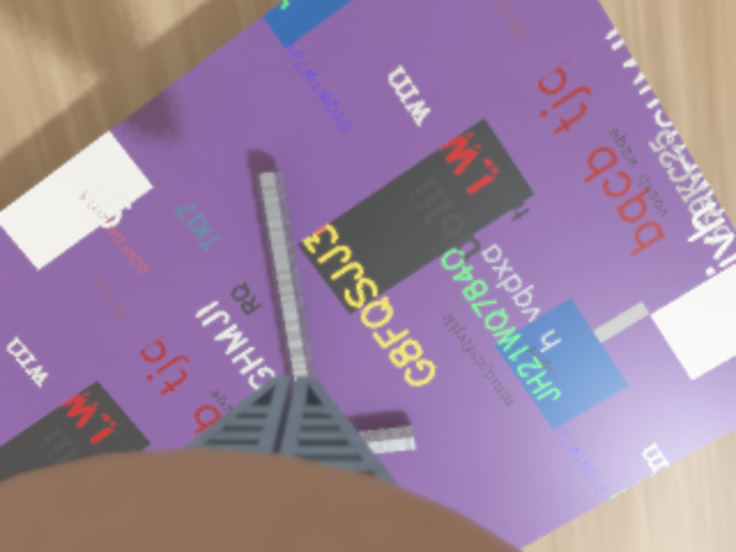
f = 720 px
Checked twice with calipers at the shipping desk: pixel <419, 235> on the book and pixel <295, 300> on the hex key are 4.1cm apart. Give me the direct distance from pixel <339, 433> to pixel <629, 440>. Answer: ~13.8cm.
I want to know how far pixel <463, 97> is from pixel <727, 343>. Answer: ~11.1cm.
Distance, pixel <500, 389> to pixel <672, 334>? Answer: ~5.4cm.
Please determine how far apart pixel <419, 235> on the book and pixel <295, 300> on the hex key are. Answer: 4.1cm.
